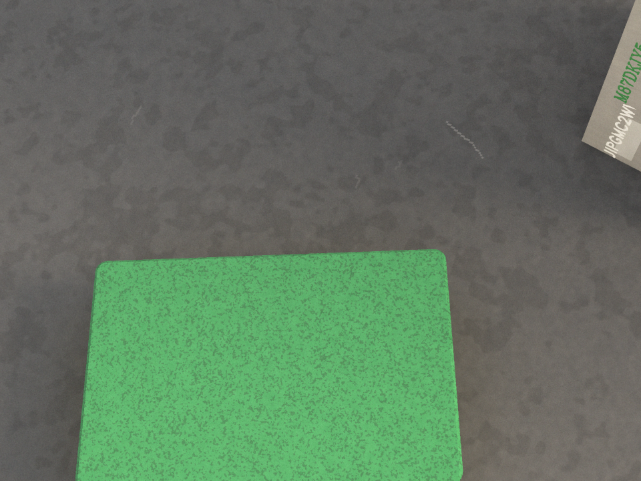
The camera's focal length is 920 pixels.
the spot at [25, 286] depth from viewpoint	0.321 metres.
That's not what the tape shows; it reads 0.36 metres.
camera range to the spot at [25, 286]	0.36 metres.
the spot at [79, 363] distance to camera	0.345 metres.
